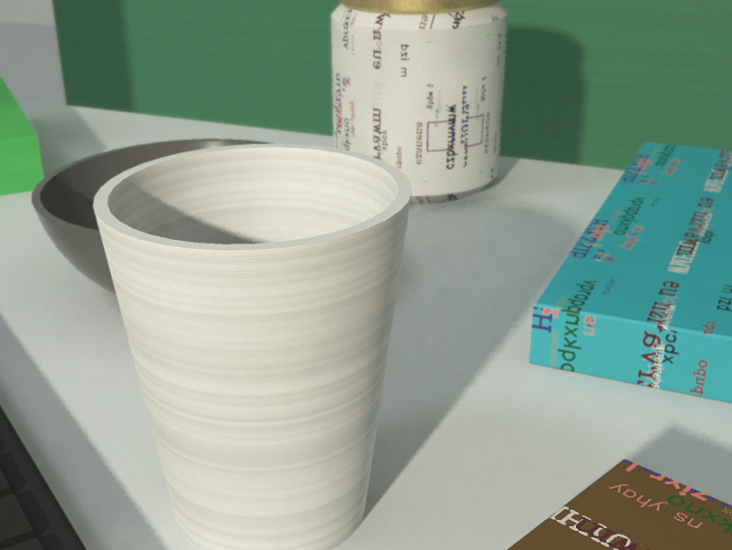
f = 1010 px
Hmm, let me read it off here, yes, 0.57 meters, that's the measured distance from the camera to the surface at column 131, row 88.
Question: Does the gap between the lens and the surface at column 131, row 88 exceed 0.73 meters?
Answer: no

